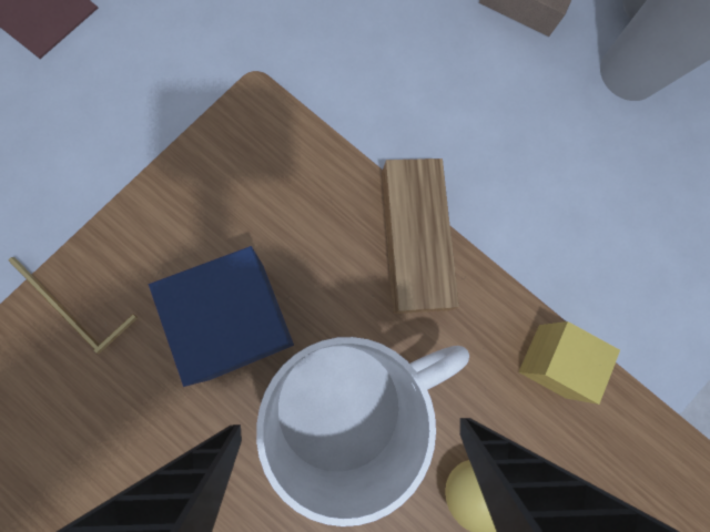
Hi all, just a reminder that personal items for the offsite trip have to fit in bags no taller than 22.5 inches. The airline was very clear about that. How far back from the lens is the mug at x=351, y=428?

11.1 inches

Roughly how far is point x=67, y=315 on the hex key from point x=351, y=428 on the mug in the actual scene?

7.6 inches

